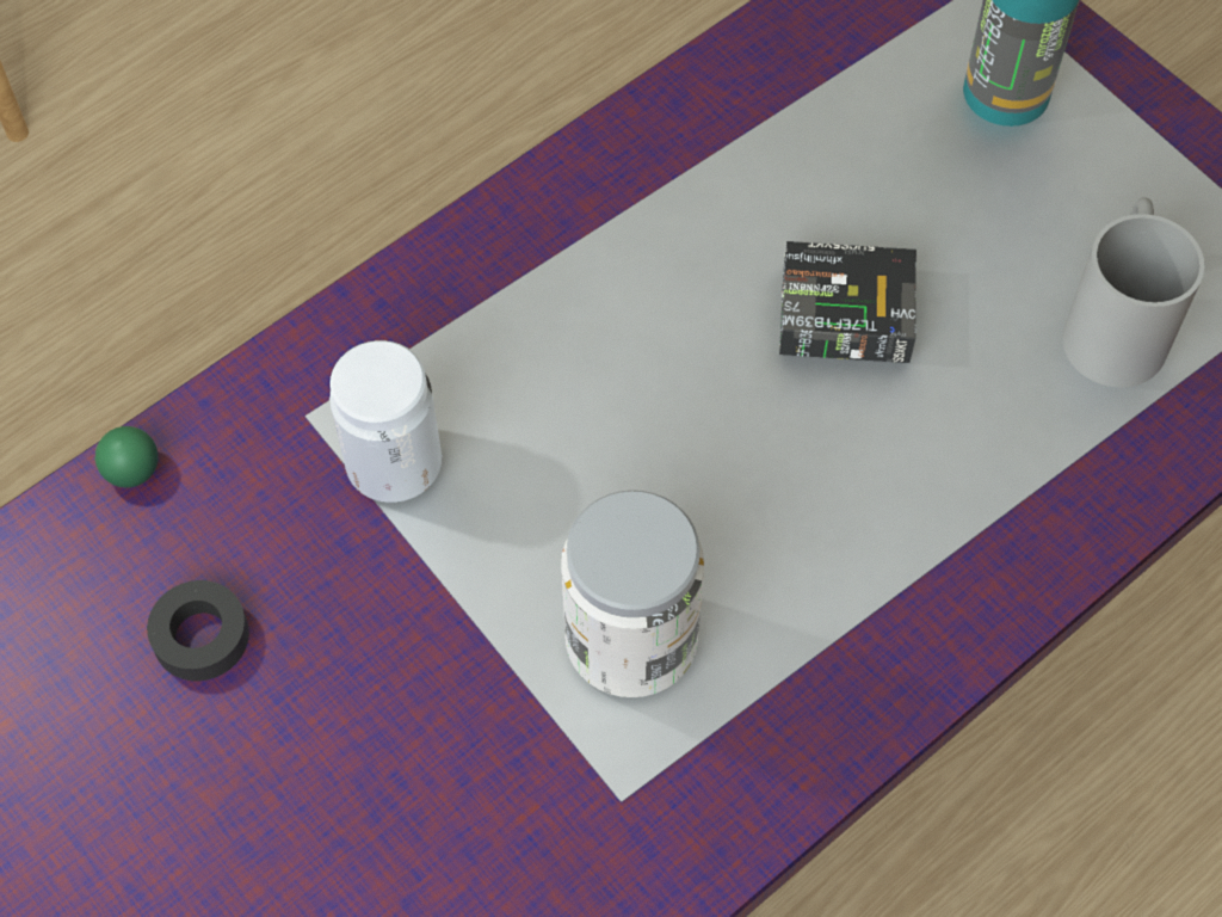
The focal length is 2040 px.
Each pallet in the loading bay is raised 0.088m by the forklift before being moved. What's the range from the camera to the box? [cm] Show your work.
Real span ≈ 8.8 cm
Endpoints: (782, 297), (915, 306)
Apparent span = √((915 − 782)² + (306 − 297)²) = 133 px
Distance from the camera = focal length × real span ÷ apparent span = 2040 × 8.8 ÷ 133 = 135.0 cm
